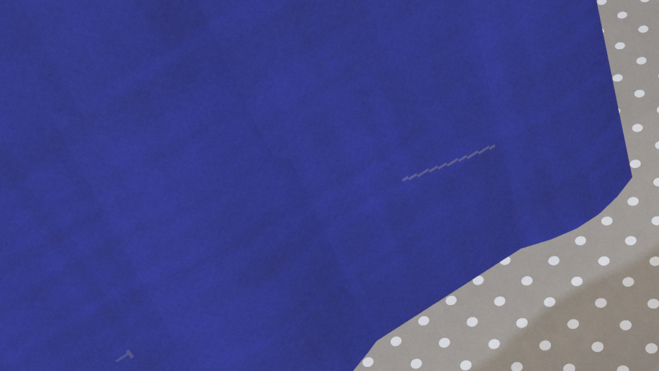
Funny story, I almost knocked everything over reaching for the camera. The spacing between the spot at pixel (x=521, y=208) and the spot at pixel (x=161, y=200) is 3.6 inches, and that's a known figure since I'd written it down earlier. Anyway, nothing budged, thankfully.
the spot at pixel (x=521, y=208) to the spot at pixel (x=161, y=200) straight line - 3.6 inches.
